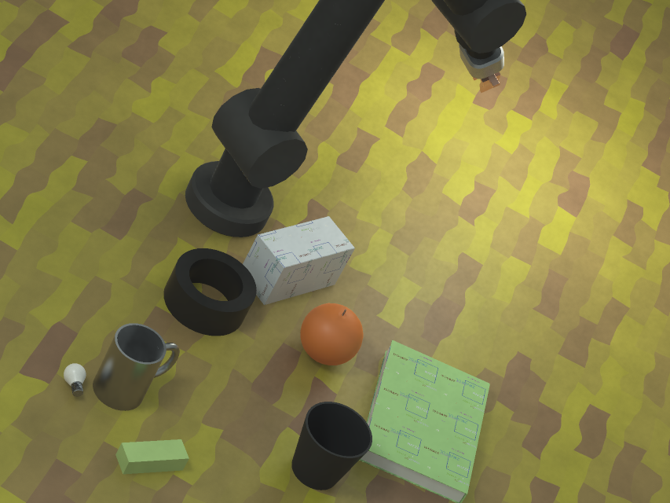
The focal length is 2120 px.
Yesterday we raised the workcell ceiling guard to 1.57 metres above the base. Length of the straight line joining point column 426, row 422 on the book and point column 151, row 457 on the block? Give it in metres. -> 0.42
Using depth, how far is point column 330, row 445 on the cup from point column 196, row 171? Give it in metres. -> 0.48
